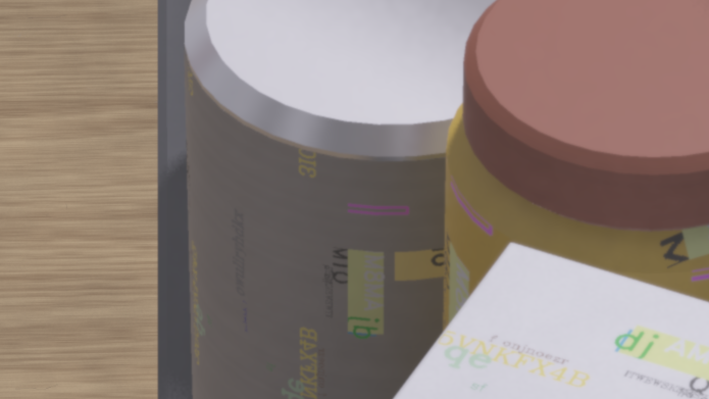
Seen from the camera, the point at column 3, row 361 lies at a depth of 228.7 cm.
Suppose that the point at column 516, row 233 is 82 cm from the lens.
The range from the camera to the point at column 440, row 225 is 89.1 cm.
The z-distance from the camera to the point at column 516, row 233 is 82 cm.
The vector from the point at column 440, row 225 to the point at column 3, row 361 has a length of 141.8 cm.
